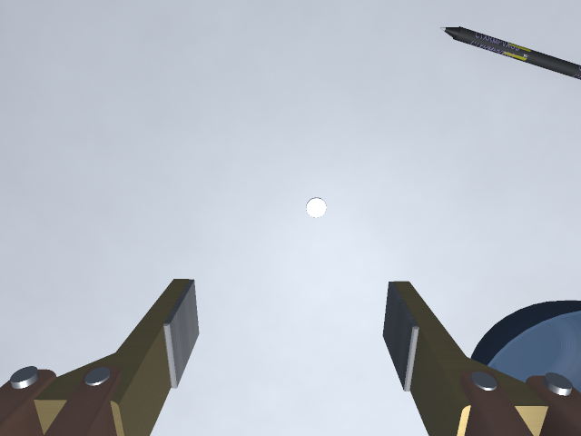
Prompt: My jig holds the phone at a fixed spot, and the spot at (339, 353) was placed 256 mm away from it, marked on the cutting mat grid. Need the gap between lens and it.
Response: 256 mm

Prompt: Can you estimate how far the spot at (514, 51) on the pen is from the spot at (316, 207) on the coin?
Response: 140 mm

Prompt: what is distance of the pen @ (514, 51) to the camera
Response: 191 mm

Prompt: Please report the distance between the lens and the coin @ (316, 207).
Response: 221 mm

